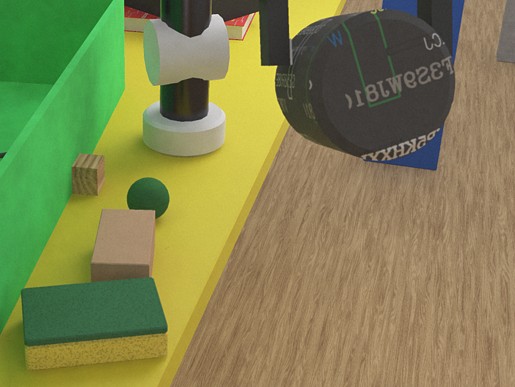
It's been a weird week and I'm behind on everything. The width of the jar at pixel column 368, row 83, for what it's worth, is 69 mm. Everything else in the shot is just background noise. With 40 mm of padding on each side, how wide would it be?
Going by the figure you gave, it's 149 mm.
